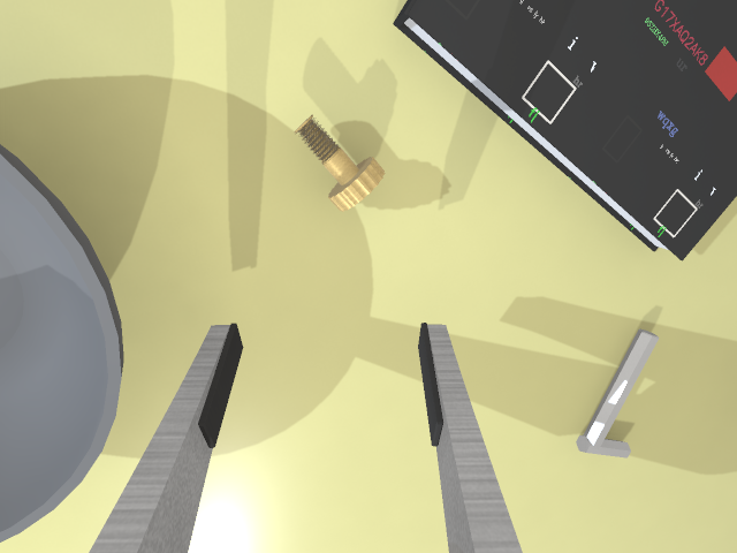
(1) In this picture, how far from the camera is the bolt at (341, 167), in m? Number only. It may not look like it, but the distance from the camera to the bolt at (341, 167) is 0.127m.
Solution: 0.127
